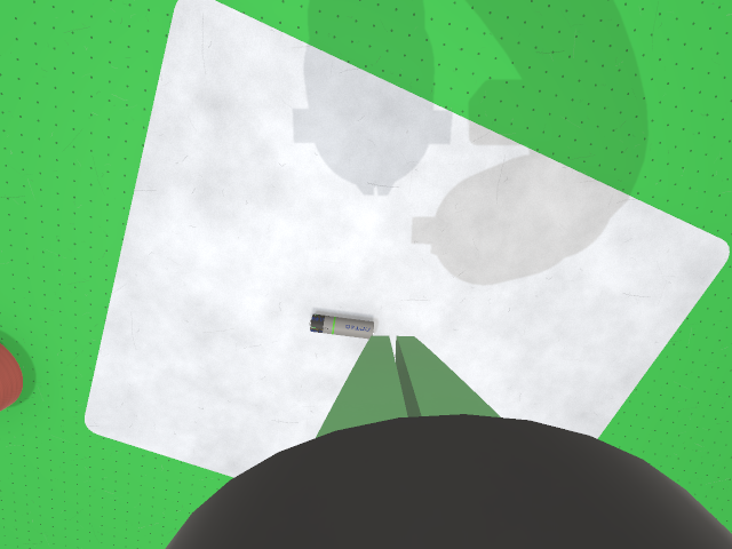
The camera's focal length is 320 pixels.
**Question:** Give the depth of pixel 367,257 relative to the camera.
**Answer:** 255 mm

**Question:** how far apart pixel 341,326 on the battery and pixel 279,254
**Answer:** 74 mm

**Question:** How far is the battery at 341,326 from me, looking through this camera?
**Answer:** 255 mm

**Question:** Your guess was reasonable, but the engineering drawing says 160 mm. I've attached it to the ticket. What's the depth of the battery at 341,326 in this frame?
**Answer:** 160 mm

